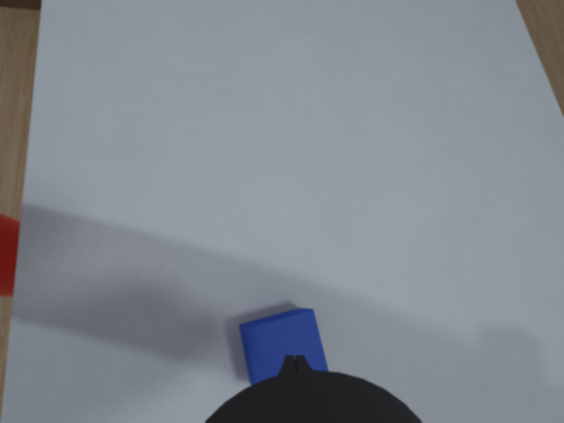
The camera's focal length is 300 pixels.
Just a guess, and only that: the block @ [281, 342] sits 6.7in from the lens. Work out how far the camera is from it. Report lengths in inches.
8in.
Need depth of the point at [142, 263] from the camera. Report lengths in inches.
9.1in.
